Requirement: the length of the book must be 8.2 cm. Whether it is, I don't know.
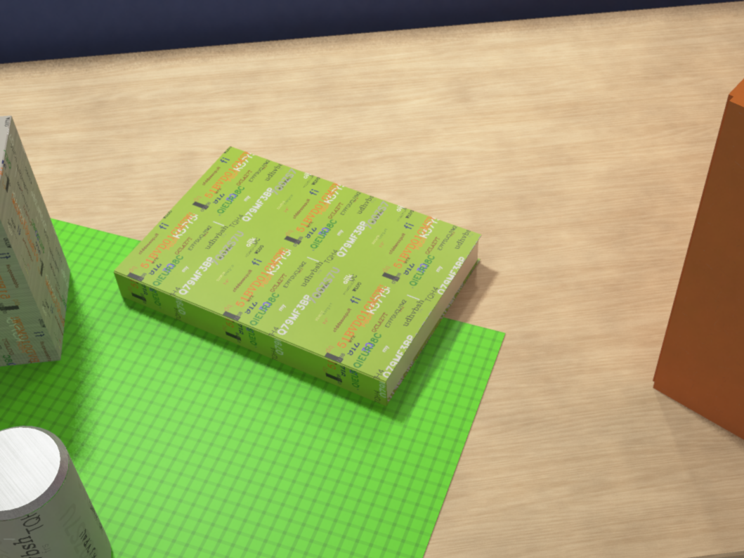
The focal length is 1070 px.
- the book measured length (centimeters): 25.1
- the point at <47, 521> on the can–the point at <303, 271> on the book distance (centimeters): 30.4
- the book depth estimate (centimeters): 86.6
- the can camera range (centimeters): 64.1
